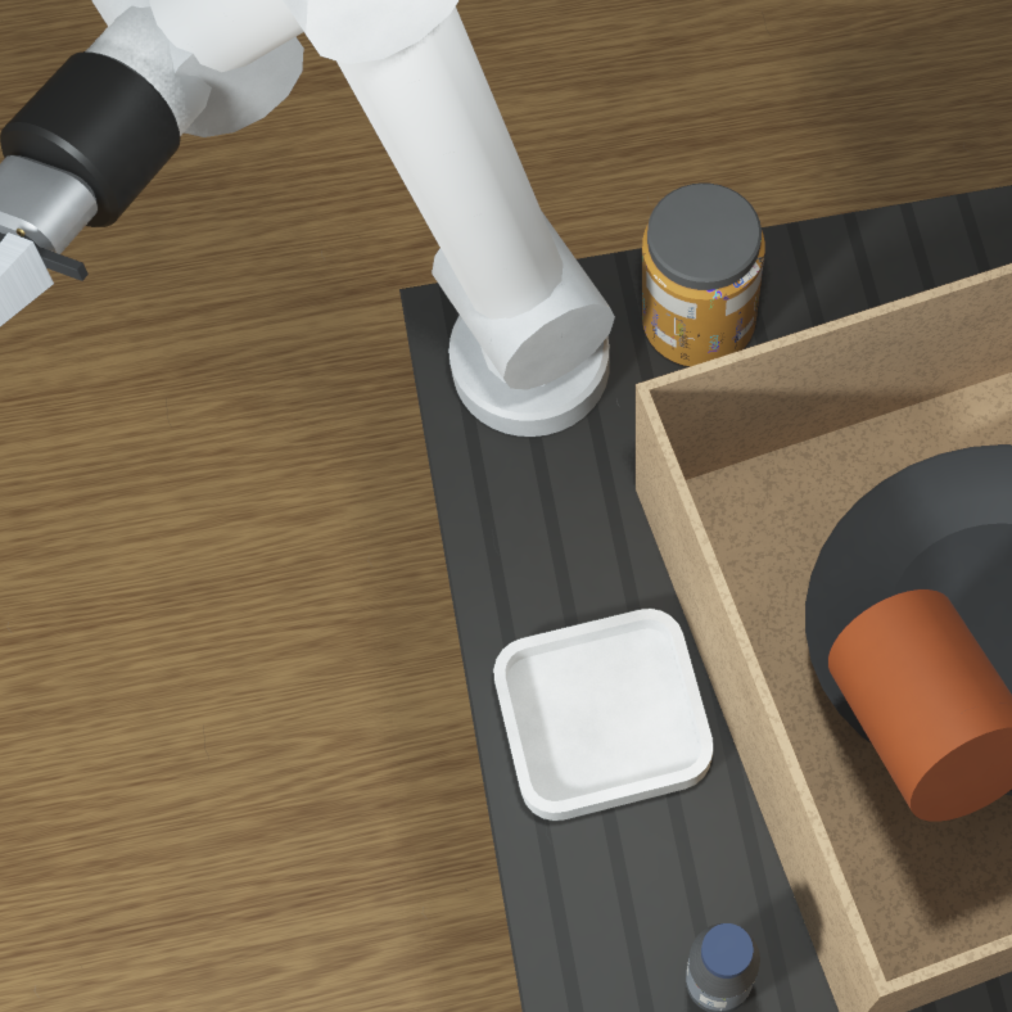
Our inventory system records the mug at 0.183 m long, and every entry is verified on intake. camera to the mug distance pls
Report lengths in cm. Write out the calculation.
Real span = 18.3 cm (from the question)
Endpoints: (872, 608), (992, 800)
Span in pixels = √((992 - 872)² + (800 - 608)²) = 226 px
Focal length ≈ 1870 px
Depth = focal length × real span / span in pixels = 1870 × 18.3 / 226 = 151.4 cm
